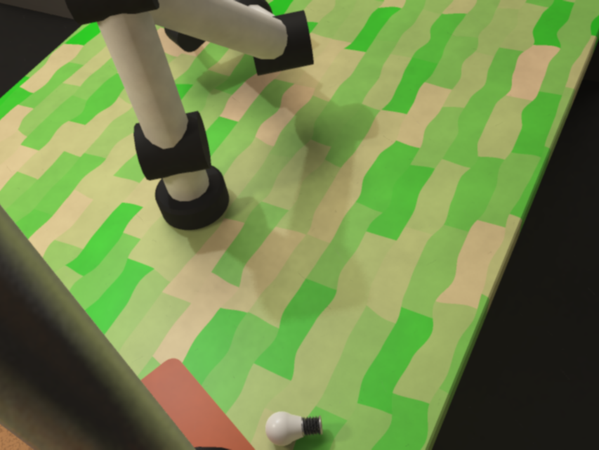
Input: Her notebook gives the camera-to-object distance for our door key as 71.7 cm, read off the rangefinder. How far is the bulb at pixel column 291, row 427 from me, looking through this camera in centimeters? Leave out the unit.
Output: 56.4
